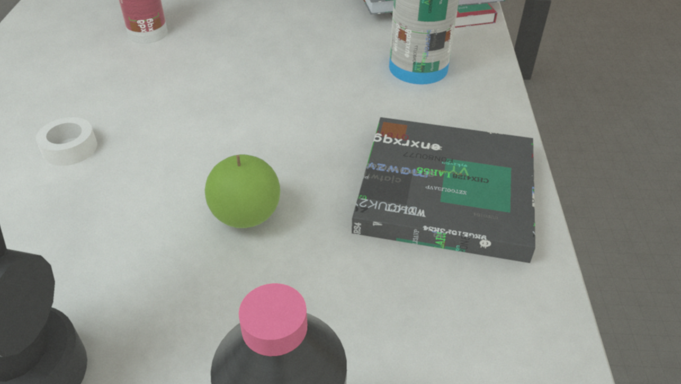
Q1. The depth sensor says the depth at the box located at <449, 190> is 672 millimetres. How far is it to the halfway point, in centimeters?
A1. 33.6 centimeters

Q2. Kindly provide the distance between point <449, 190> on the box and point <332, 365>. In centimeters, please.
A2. 33.9 centimeters

